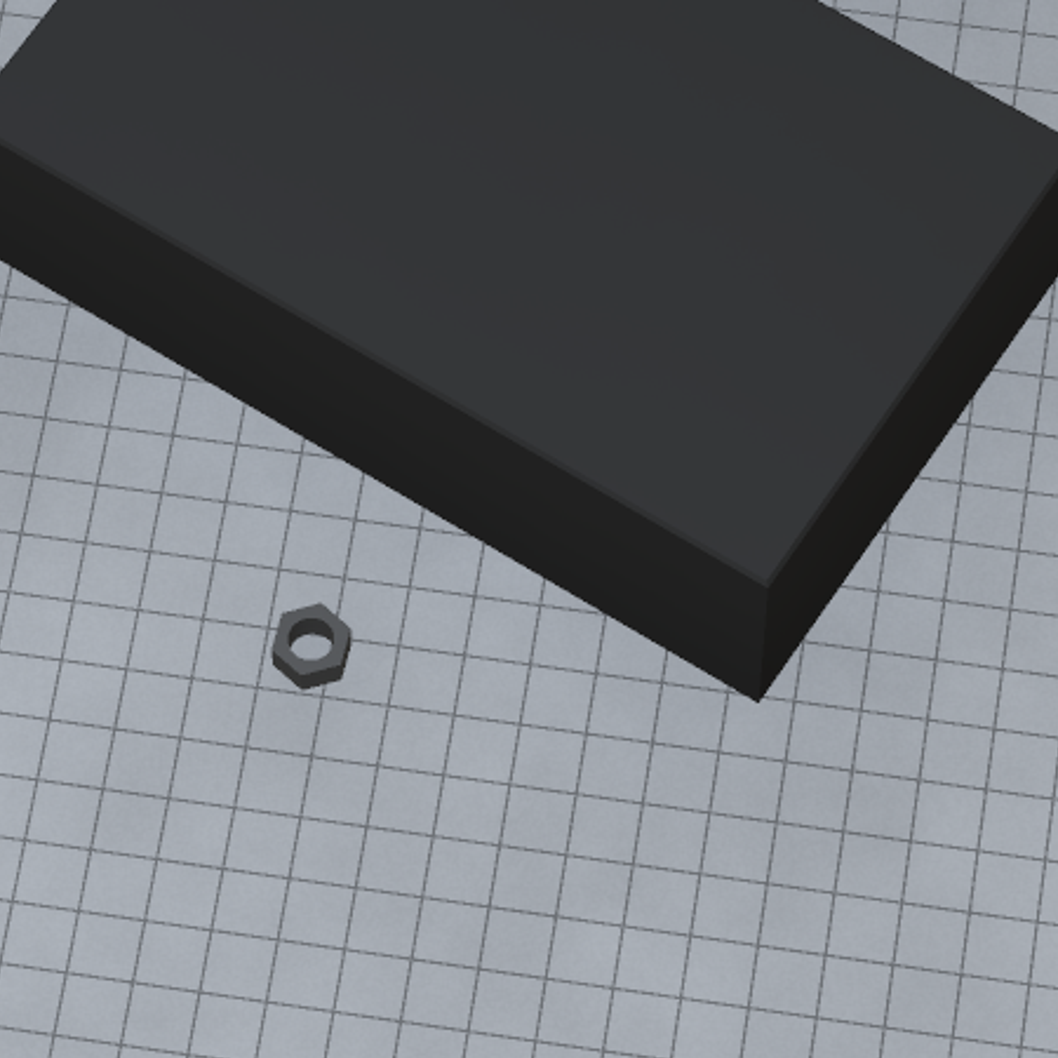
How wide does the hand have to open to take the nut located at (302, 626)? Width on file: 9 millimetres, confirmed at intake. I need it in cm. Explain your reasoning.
Real size = 0.9 cm (from the question)
So the width is 0.9 cm.
